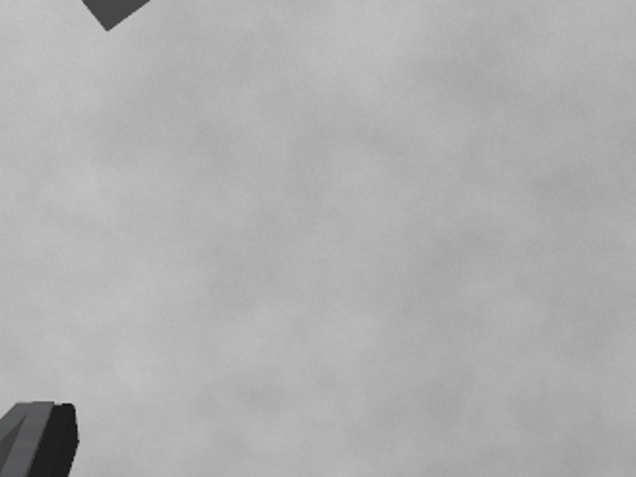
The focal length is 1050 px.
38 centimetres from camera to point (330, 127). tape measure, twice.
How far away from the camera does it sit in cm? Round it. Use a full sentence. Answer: In camera coordinates, point (330, 127) has a depth of 38 centimetres.
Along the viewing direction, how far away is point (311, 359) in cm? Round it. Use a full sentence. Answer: In camera coordinates, point (311, 359) has a depth of 43 centimetres.
